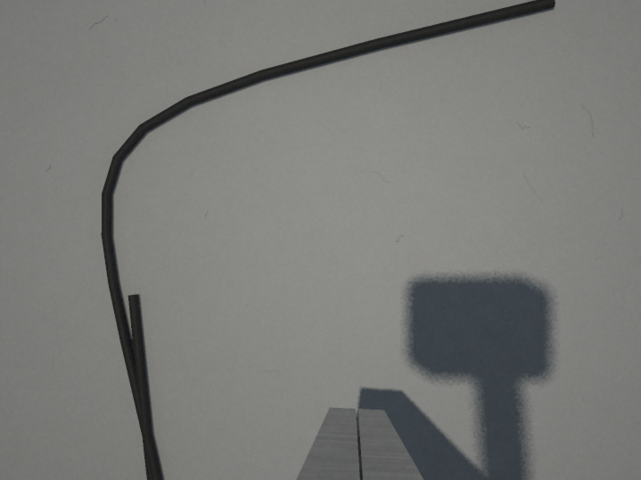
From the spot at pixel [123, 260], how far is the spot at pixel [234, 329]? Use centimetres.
5.8 centimeters
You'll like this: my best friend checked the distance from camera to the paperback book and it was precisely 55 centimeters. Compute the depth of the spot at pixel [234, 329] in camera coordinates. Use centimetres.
21.3 centimeters
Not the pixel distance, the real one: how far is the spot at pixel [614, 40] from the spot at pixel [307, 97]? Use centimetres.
11.5 centimeters
